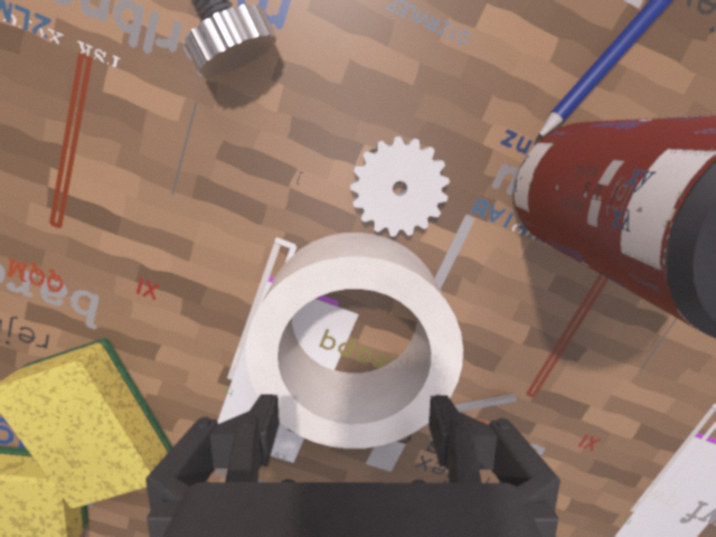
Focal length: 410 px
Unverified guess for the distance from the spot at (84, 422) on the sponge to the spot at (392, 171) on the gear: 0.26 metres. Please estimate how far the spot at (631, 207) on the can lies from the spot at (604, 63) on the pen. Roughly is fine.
0.11 metres

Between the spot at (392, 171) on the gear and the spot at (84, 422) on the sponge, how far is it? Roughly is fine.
0.22 metres

